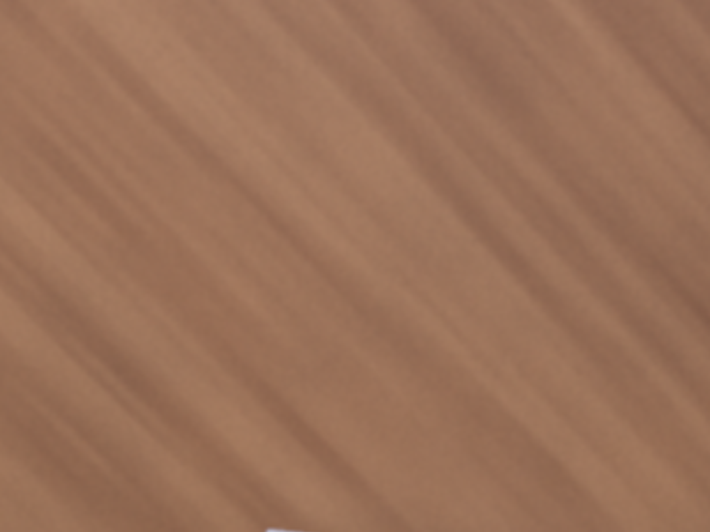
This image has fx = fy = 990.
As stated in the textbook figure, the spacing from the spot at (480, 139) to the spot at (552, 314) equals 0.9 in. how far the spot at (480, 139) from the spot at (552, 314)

0.9 in

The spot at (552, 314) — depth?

4.7 in

